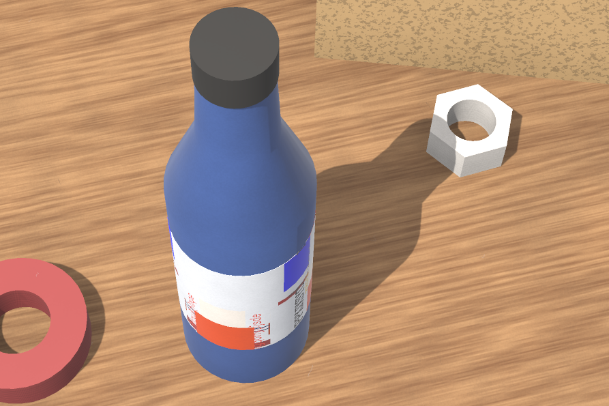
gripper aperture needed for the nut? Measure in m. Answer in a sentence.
The span of the nut from edge to edge is 0.038 m.

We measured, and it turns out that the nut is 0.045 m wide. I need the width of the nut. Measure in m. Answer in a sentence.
The physical width of the nut comes out to 0.045 m.

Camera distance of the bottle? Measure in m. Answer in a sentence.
The bottle sits 0.596 m from the camera.

